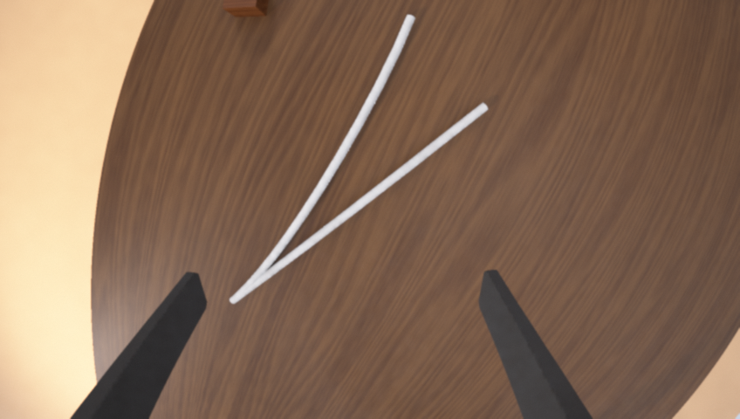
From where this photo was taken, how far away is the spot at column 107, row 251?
Around 25.1 cm
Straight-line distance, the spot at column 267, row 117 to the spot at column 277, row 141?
Around 1.9 cm
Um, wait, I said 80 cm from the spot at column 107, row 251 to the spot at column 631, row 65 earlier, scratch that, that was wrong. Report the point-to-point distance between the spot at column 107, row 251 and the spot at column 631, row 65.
Around 49.3 cm
